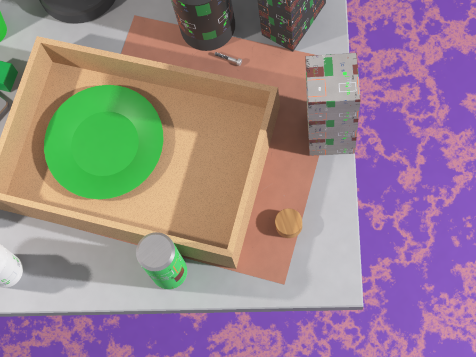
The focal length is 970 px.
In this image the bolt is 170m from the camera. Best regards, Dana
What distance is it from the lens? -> That 170m doesn't fit this picture. I'd estimate 1.51m.
